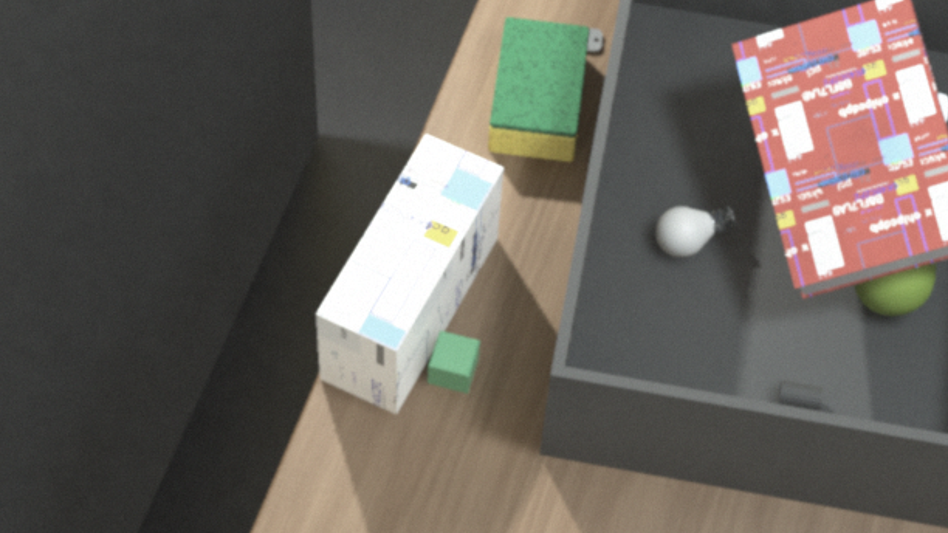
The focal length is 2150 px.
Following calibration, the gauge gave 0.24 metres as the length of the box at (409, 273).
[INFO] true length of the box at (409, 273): 0.24 metres
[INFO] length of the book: 0.24 metres
